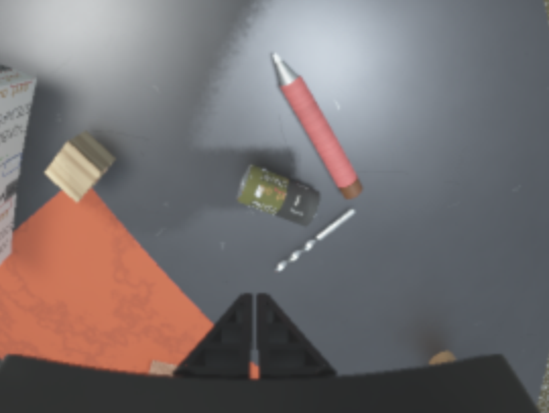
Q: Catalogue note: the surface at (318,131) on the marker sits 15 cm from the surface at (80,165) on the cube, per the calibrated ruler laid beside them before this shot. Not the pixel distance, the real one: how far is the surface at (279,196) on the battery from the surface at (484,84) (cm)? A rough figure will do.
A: ~17 cm.
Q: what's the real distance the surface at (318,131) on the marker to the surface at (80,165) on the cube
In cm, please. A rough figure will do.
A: 15 cm.
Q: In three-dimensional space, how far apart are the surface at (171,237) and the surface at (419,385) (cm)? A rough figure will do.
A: ~23 cm.
